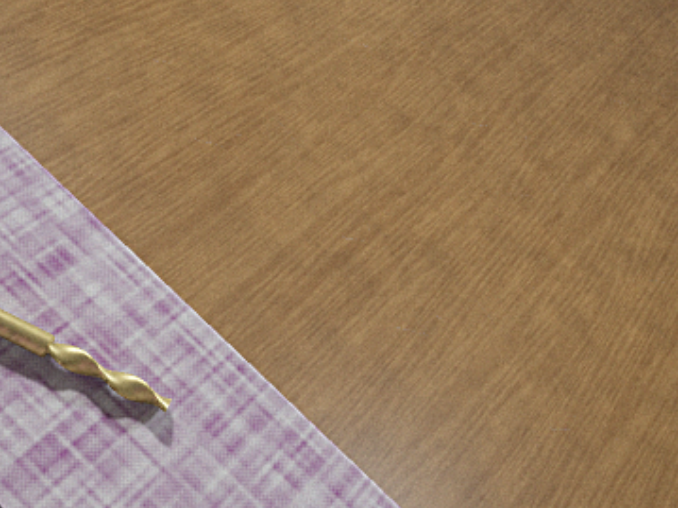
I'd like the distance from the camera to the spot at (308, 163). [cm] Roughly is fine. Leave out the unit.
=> 133
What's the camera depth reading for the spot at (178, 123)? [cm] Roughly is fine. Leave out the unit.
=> 127
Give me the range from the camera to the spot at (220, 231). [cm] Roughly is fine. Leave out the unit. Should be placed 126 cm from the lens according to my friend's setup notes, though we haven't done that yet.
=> 119
